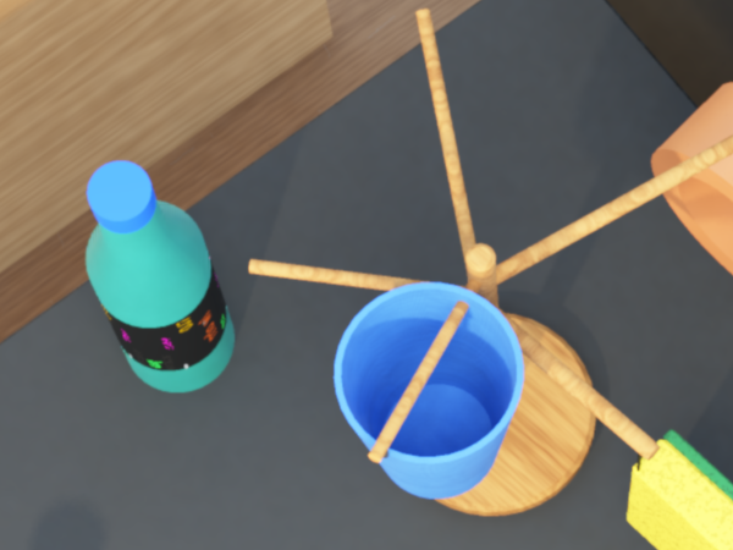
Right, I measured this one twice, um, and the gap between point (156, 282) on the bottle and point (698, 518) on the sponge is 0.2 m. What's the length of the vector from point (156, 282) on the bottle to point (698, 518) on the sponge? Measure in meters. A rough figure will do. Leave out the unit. 0.2
